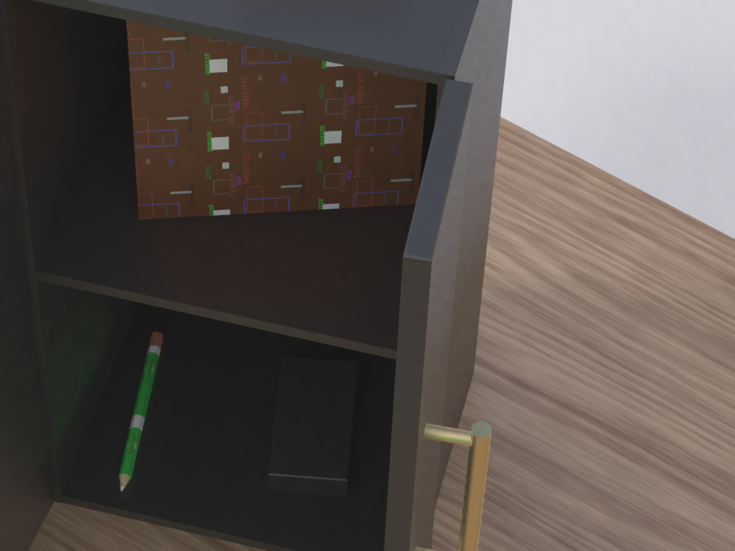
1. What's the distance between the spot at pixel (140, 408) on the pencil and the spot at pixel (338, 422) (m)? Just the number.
0.13
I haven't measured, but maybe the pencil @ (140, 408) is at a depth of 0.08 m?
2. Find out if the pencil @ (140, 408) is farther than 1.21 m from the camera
Yes.
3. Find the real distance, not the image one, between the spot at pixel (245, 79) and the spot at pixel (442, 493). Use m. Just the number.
0.39
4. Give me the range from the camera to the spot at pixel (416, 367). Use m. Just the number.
1.29
